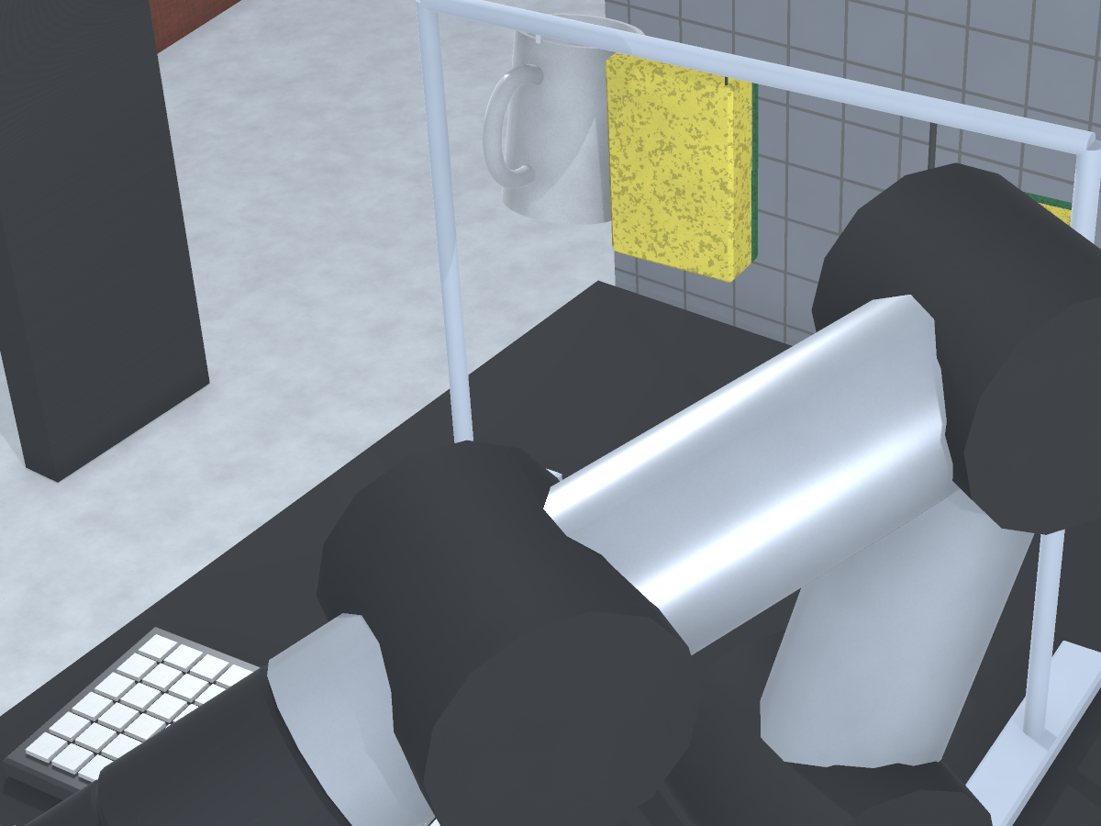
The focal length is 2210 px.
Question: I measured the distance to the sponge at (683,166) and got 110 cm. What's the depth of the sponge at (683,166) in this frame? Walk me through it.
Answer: Distance = 110.0 cm (given)
So the depth is 110.0 cm.
